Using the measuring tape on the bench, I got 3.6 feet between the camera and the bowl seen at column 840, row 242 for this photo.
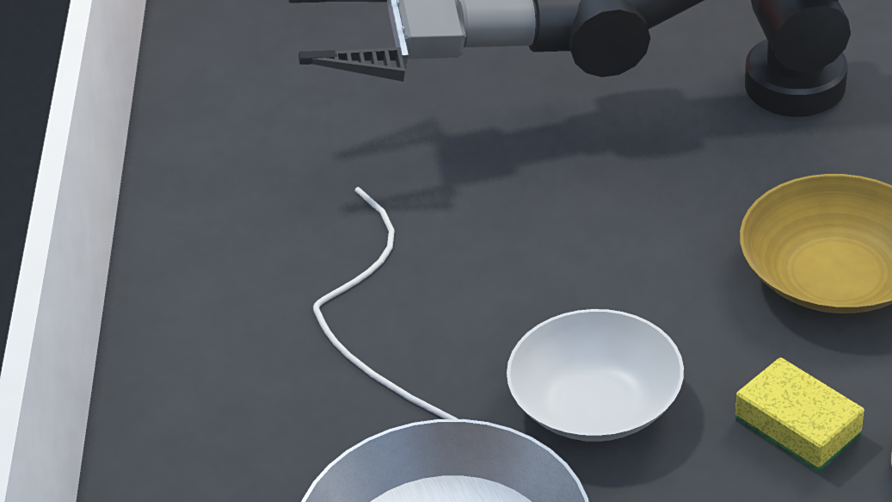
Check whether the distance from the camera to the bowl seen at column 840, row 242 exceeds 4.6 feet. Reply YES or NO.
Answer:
NO.
